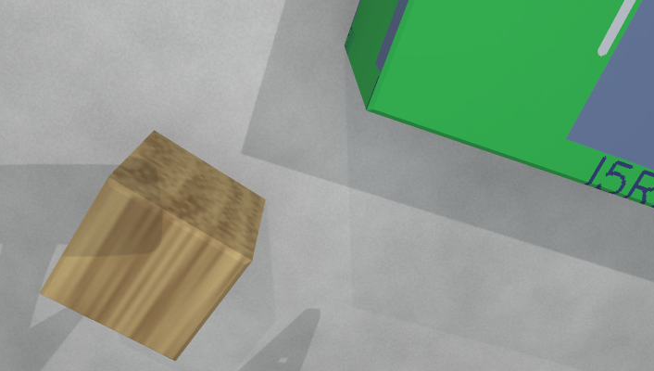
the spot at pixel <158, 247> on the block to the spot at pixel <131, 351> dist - 90 mm
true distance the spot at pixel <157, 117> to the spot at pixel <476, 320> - 142 mm
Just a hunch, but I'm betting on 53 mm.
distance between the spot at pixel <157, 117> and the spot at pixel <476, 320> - 142 mm
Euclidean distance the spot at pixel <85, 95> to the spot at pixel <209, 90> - 40 mm
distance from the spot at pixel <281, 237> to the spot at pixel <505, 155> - 110 mm
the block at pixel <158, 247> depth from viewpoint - 137 mm
